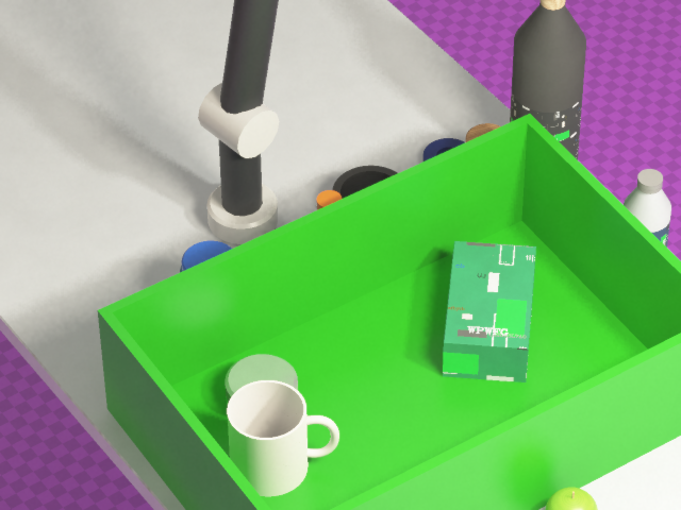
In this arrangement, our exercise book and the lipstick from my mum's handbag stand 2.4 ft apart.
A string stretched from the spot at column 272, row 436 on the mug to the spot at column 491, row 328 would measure 0.9 ft.
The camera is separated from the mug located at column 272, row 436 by 10.7 ft.
